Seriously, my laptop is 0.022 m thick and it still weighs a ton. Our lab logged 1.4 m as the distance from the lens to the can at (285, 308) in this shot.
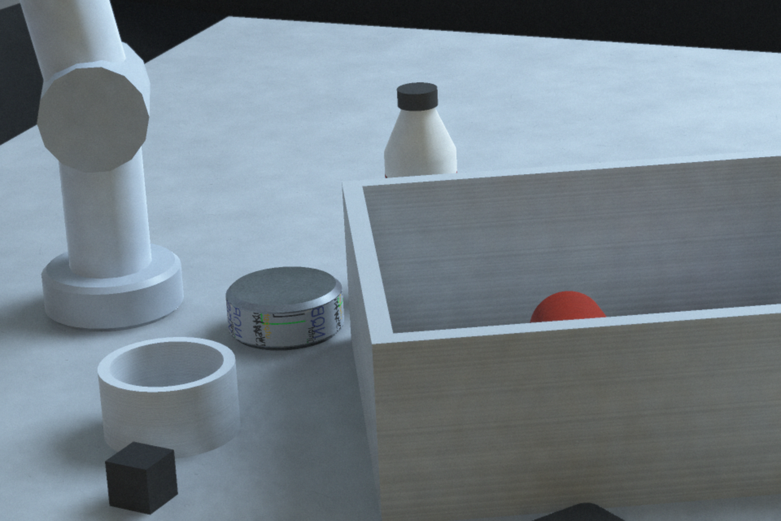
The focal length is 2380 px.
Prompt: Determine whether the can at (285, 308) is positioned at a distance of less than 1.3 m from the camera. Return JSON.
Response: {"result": false}

